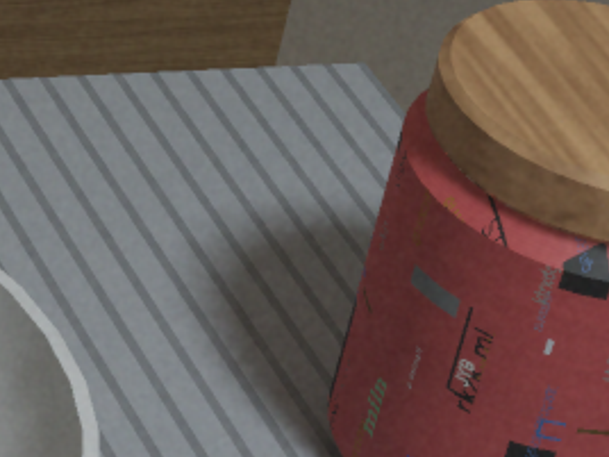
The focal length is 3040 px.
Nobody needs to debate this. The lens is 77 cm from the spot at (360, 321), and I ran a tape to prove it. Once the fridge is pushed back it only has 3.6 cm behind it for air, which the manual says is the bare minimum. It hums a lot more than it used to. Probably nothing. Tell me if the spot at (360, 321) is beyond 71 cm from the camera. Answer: yes
